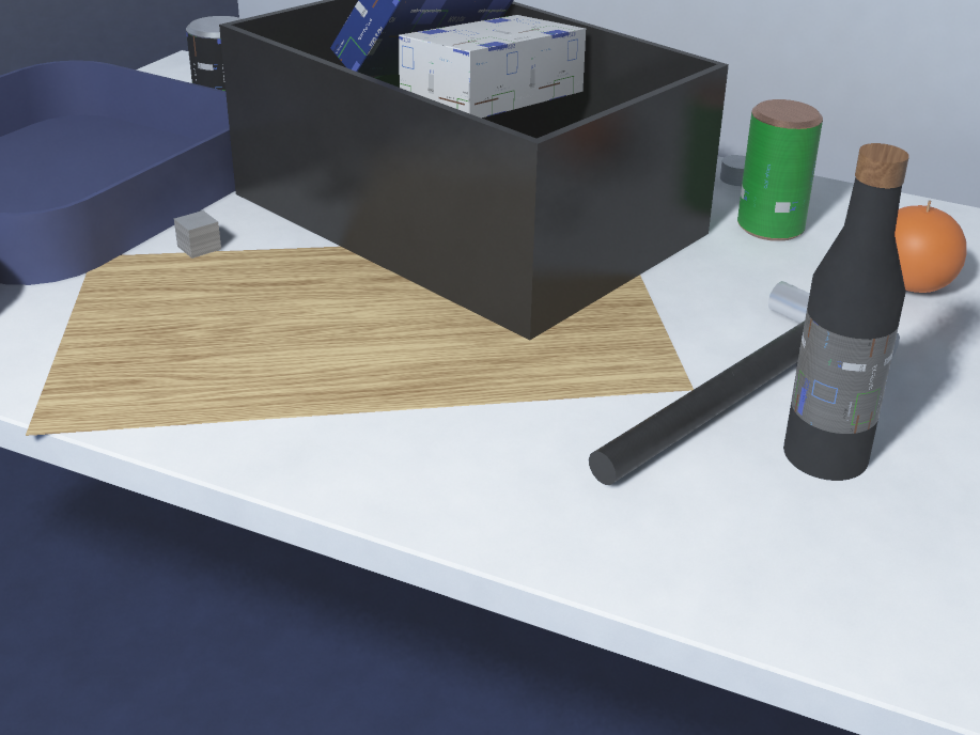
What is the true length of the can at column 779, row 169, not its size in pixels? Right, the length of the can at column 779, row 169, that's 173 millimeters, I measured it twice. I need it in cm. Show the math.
Actual size = 17.3 cm (from the question)
There's nothing to calculate: the length is 17.3 cm.
